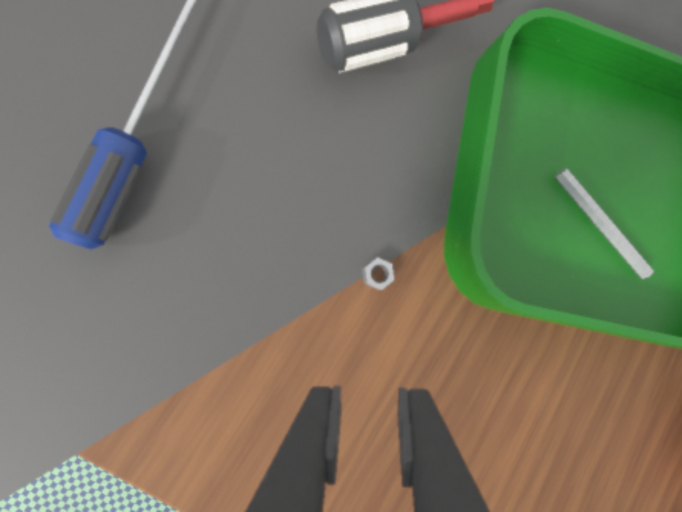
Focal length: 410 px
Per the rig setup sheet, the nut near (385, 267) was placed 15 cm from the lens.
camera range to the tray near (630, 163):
18 cm
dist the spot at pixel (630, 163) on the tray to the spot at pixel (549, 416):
12 cm
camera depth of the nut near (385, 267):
15 cm
